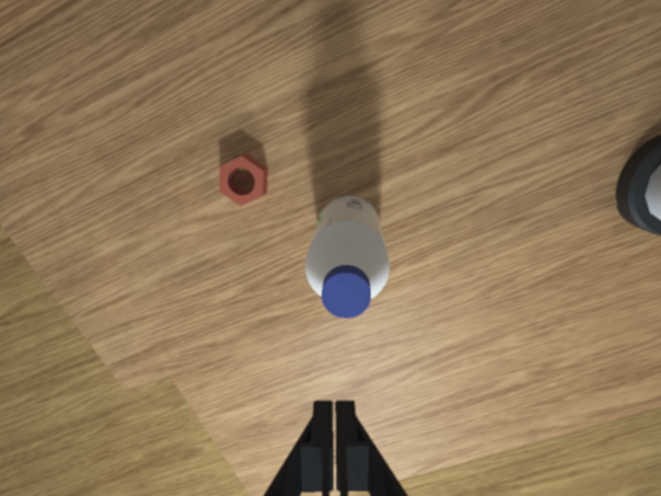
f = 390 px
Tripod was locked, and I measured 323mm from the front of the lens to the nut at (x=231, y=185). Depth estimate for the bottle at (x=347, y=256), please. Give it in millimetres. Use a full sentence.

The z-distance from the camera to the bottle at (x=347, y=256) is 226mm.

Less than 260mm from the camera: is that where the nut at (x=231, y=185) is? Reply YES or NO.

NO

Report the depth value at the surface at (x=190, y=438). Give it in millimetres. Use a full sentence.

Relative to the camera, the surface at (x=190, y=438) sits at a depth of 1223mm.

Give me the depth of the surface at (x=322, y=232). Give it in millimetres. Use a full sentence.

The surface at (x=322, y=232) is at a depth of 250mm.

